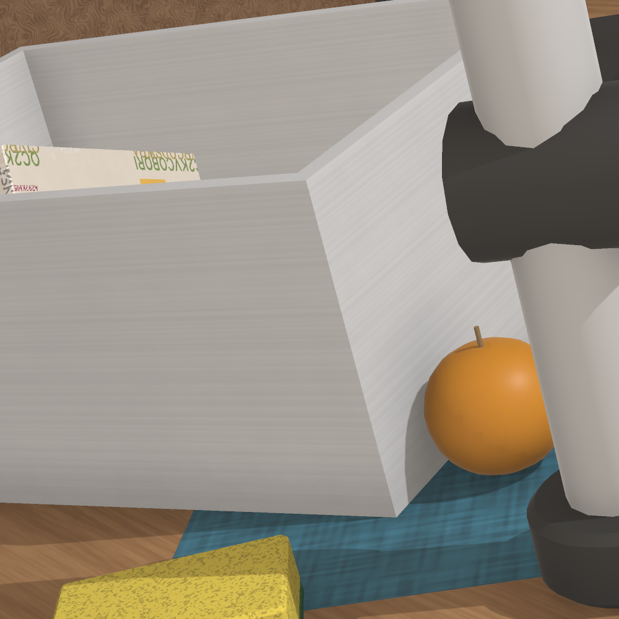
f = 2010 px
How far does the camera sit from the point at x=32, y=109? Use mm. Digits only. 1322
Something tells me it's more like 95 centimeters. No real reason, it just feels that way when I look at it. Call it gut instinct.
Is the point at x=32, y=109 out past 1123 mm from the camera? Yes.
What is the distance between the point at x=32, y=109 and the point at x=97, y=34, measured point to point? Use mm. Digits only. 452
